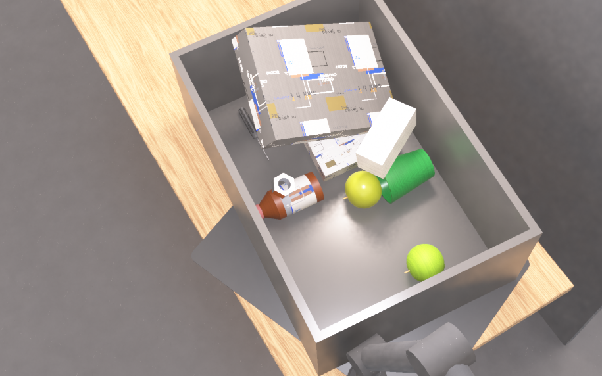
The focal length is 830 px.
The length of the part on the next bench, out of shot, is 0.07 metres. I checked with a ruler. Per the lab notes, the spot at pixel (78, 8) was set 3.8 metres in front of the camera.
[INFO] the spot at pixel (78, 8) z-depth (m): 3.8
